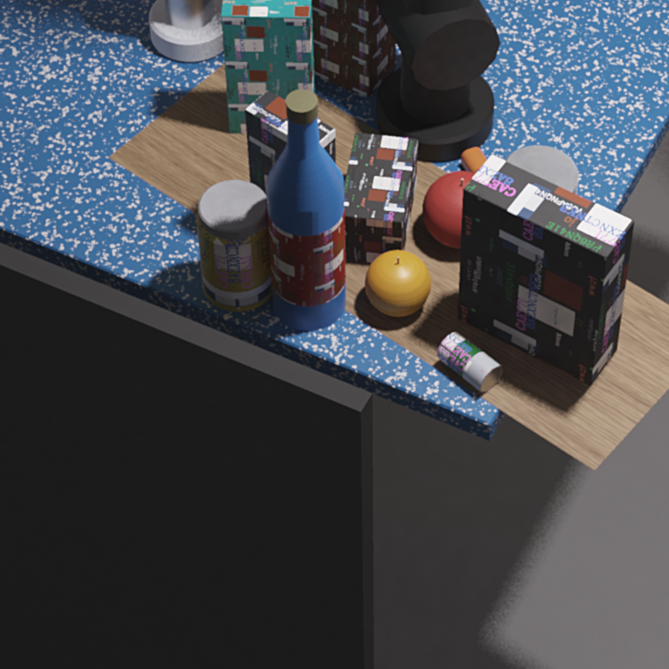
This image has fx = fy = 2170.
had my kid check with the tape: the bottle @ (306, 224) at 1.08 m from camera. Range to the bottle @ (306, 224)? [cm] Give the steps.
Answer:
Distance from the camera = 108.0 cm (given)
Answer: 108.0 cm
